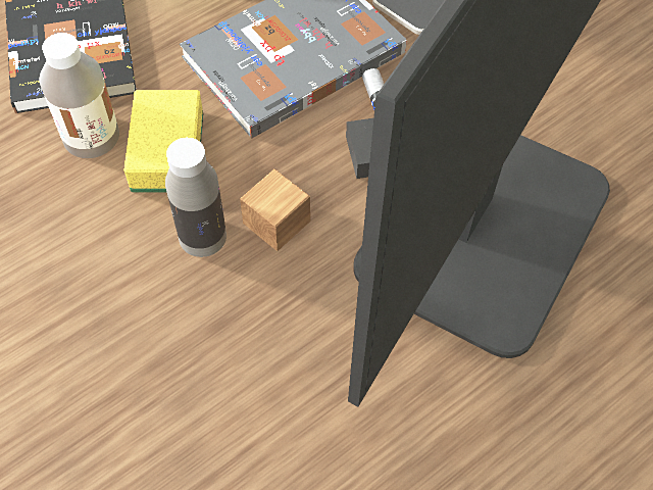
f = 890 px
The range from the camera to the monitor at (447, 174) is 0.489 metres.
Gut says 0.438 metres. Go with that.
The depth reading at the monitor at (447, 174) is 0.489 metres.
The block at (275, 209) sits 0.775 metres from the camera.
